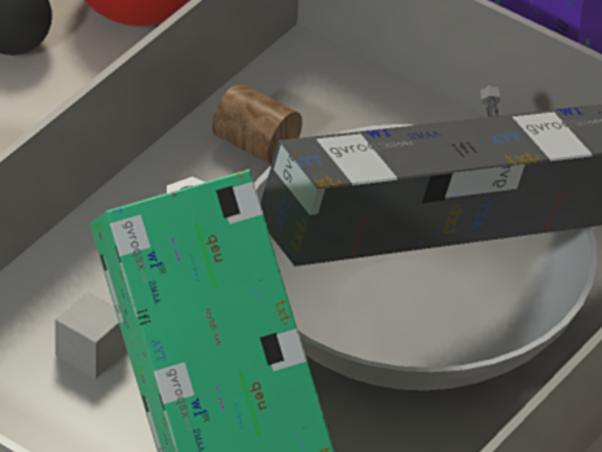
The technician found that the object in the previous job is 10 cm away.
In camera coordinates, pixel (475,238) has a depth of 158 cm.
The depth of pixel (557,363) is 162 cm.
